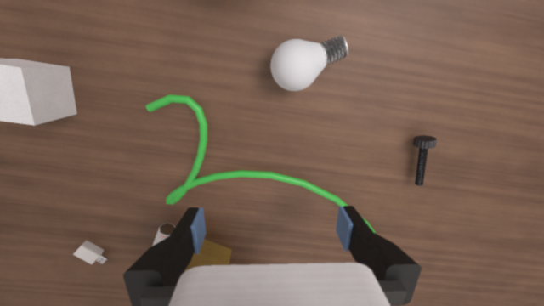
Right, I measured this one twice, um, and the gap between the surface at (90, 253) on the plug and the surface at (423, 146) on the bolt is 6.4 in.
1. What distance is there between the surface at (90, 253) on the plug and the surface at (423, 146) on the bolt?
6.4 in
